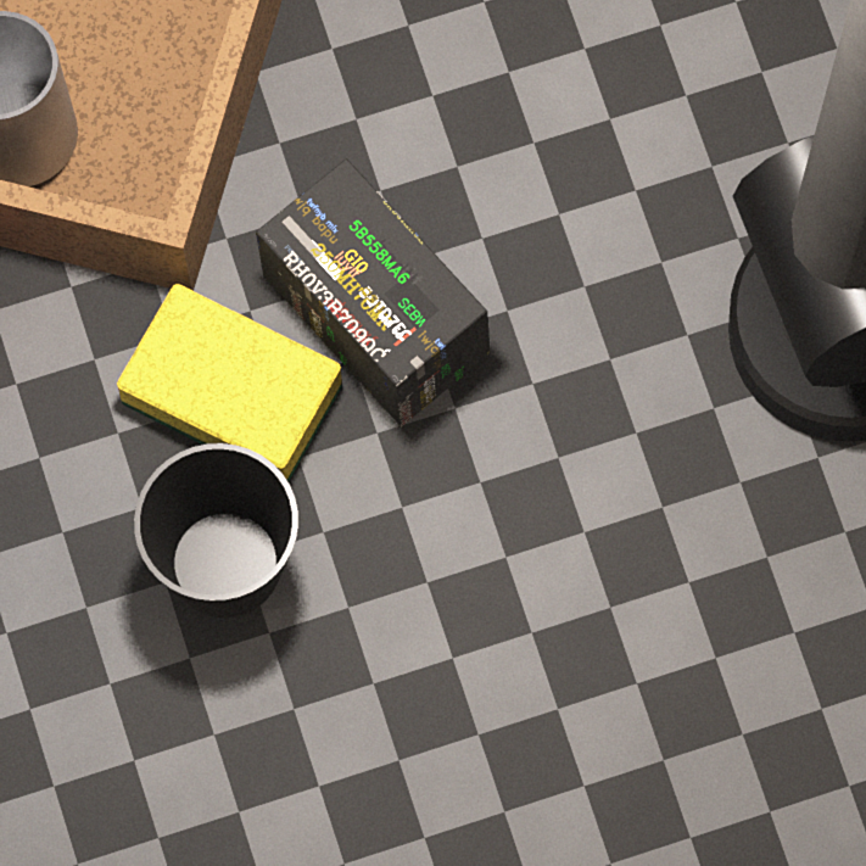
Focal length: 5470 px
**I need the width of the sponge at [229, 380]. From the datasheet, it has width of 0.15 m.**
0.15 m

